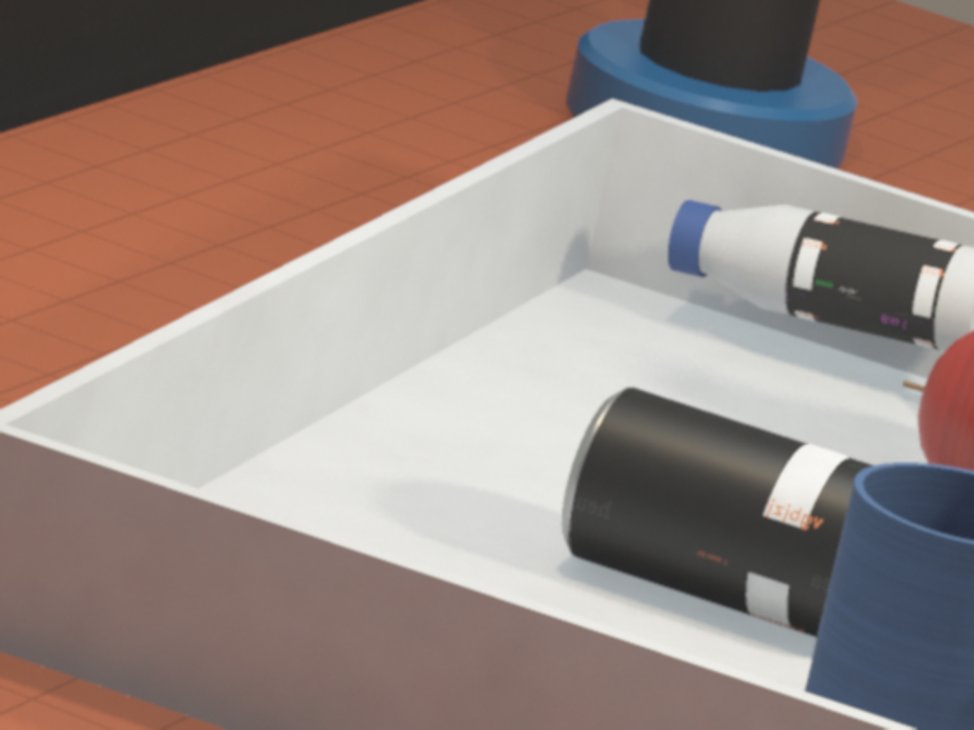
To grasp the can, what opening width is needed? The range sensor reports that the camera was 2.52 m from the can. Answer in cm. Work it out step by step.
Depth ~ 252.0 cm (as stated)
Edges: (681, 591), (736, 421)
Span in the image = sqrt((736 - 681)**2 + (591 - 421)**2) = 179 px
Focal length ~ 6940 px
Physical span = depth * span in the image / focal length = 252.0 * 179 / 6940 = 6.5 cm
